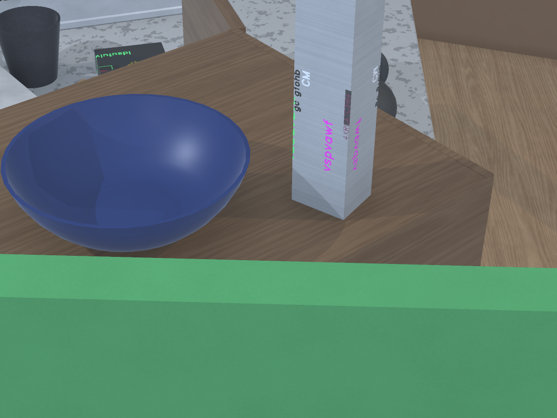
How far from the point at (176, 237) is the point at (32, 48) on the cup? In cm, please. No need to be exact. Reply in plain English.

The vector from the point at (32, 48) on the cup to the point at (176, 237) has a length of 62cm.

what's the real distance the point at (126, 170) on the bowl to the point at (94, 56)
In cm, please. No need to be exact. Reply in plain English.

The distance from the point at (126, 170) on the bowl to the point at (94, 56) is 54cm.

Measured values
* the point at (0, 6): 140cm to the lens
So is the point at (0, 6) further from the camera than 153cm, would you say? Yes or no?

No

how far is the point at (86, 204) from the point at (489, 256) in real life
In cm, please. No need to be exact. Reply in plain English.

Taking depth into account, the point at (489, 256) and the point at (86, 204) are 185cm apart.

